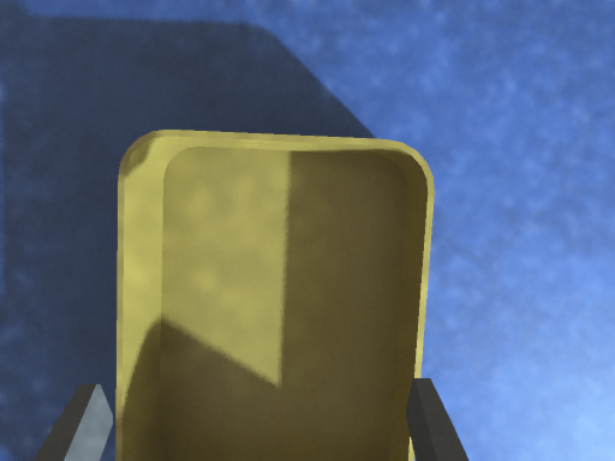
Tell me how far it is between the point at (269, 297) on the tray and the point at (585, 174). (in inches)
Approximately 6.3 inches.
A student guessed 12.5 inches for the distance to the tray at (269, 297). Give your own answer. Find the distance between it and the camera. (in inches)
Approximately 8.5 inches.
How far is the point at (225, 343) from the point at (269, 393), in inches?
Approximately 1.3 inches.
